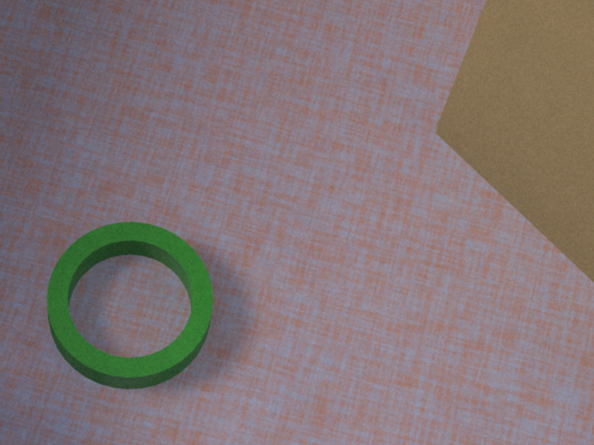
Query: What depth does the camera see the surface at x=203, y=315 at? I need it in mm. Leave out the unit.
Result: 1037
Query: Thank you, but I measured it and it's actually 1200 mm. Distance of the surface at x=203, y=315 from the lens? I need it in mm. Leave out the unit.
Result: 1200
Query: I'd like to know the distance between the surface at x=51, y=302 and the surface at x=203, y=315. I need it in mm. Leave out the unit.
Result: 107
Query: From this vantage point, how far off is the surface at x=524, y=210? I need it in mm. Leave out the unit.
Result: 1278
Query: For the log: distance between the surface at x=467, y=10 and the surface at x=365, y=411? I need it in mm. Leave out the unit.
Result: 344
